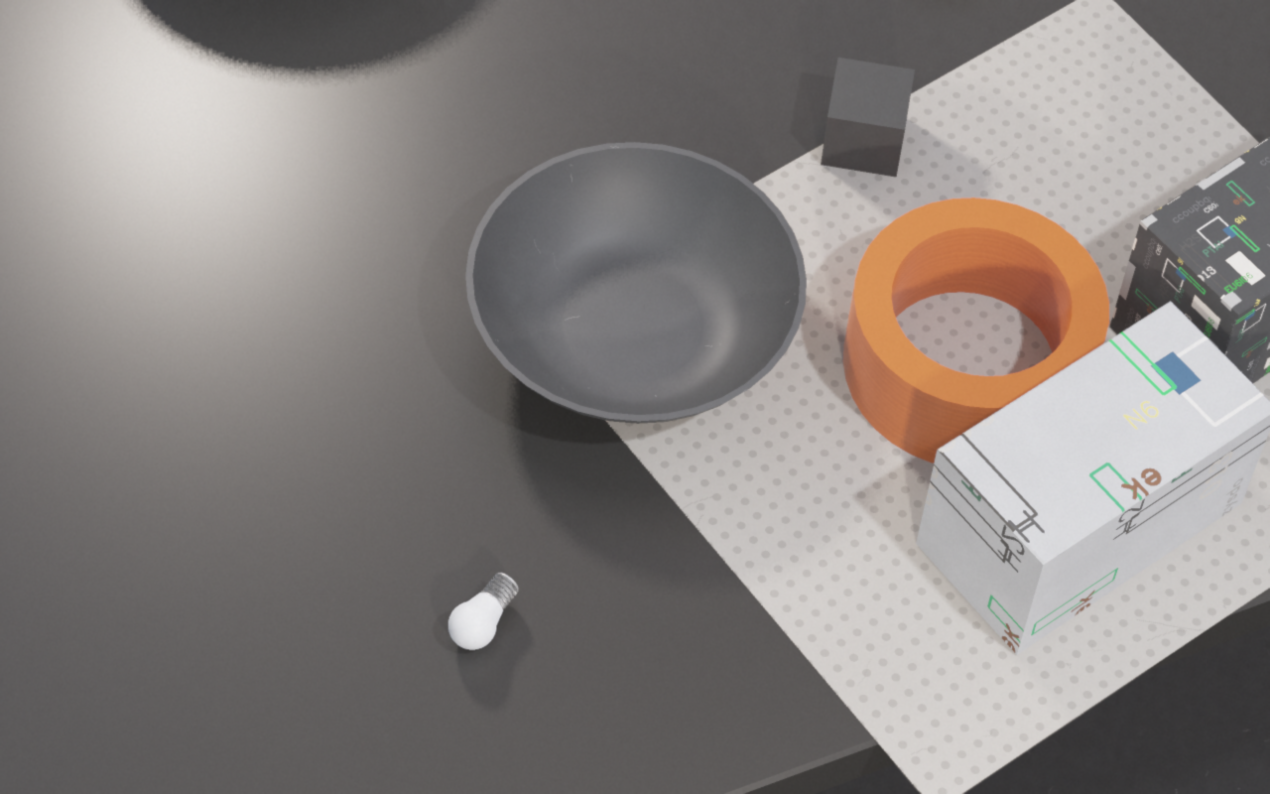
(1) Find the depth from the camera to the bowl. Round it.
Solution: Looks like 5 feet.
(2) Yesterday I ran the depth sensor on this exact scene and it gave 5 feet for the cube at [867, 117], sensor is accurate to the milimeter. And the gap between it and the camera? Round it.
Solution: 5 feet from the camera.
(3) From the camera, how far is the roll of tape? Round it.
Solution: The camera is 5 feet from the roll of tape.
